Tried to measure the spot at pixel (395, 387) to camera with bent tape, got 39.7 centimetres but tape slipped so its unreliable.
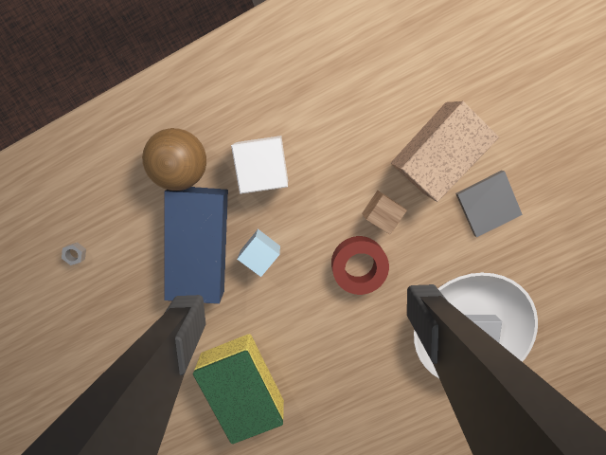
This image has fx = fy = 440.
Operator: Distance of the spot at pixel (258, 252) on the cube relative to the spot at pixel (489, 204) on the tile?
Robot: about 23.6 centimetres
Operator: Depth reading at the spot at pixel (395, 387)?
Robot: about 50.6 centimetres
